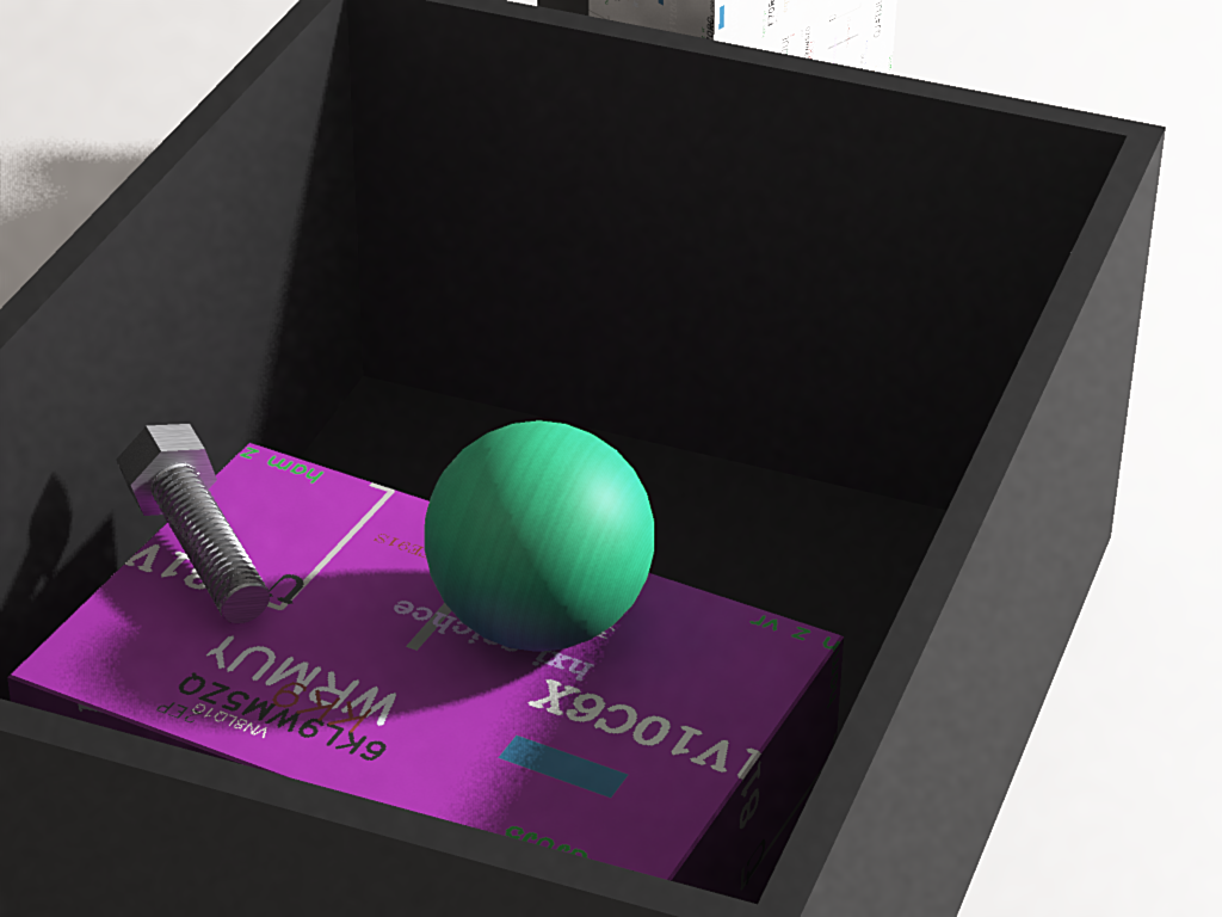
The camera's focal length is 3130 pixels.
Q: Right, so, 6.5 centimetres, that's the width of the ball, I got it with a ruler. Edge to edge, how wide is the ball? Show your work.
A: Actual size ≈ 6.5 cm (from the question)
There's nothing to calculate: the width is 6.5 cm.
